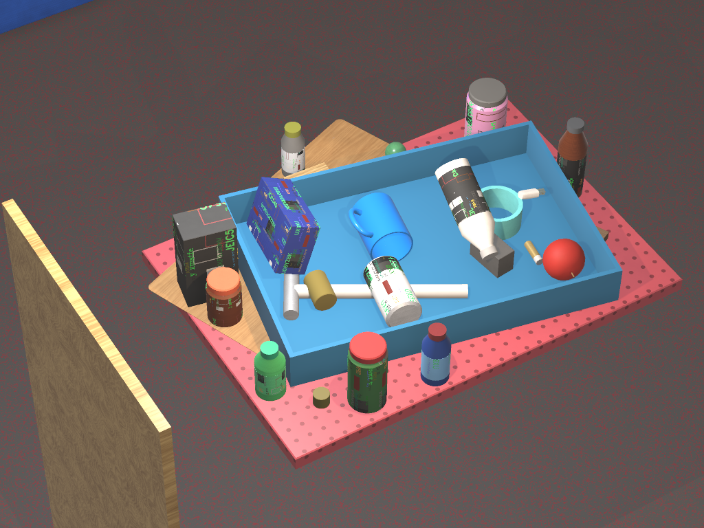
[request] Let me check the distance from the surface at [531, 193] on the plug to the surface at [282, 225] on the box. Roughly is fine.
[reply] Approximately 0.5 m
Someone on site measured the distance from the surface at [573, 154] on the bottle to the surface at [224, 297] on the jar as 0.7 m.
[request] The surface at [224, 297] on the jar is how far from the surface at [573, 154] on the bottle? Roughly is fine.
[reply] 0.7 m
